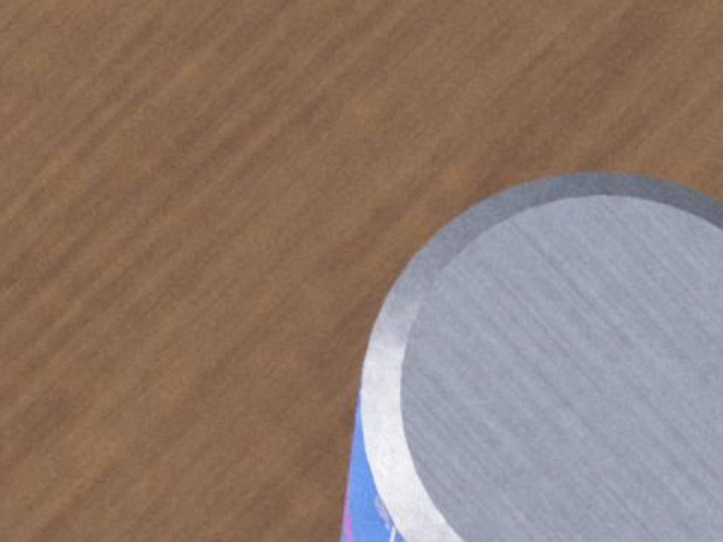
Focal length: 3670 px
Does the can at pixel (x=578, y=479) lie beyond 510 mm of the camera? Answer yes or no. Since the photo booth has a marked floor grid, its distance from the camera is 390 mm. no
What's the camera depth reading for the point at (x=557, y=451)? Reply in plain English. 391 mm.
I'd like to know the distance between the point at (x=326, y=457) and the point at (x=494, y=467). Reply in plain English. Straight line: 138 mm.
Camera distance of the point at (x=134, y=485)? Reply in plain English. The depth is 525 mm.
